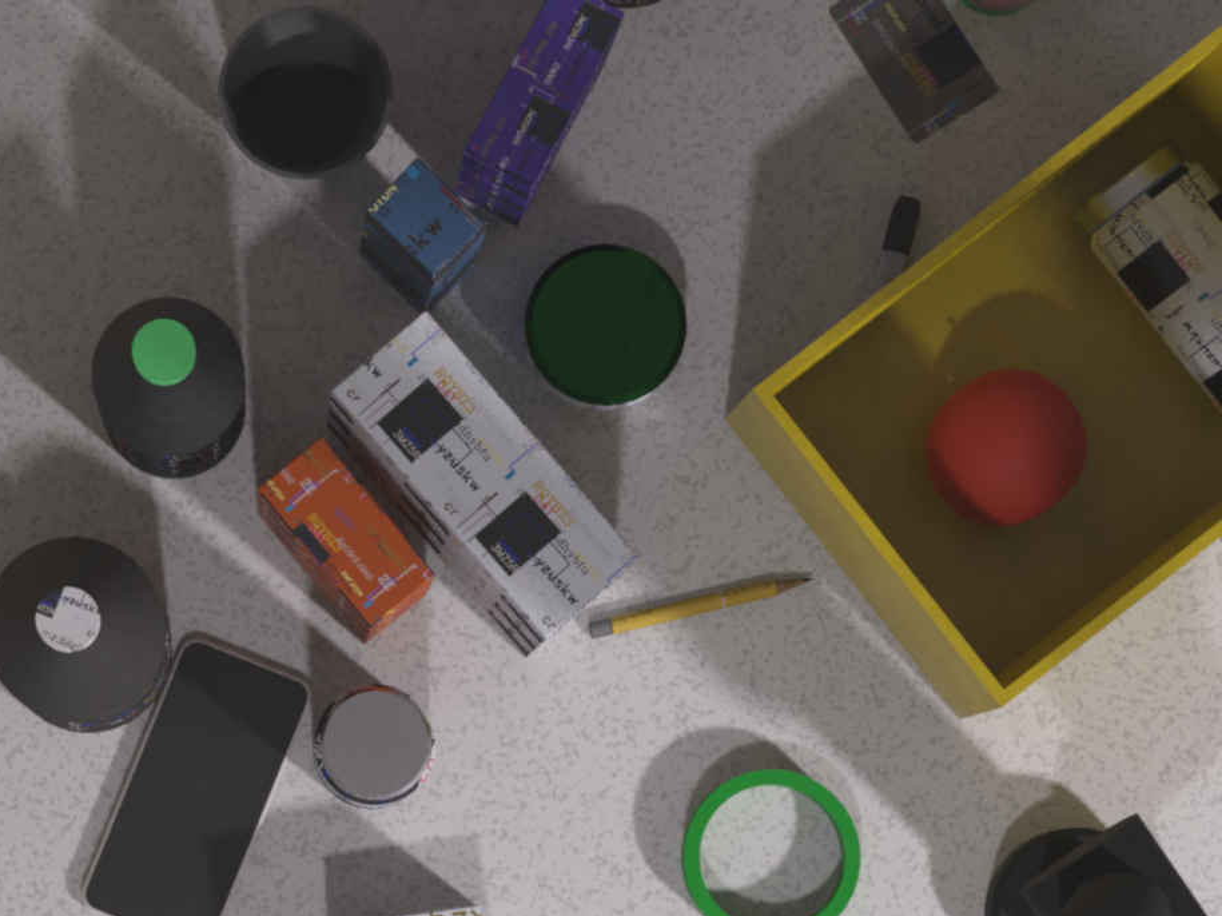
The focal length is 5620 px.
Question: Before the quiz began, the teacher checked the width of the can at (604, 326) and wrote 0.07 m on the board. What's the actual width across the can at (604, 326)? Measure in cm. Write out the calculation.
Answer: Actual span = 7.0 cm (given)
So the width is 7.0 cm.
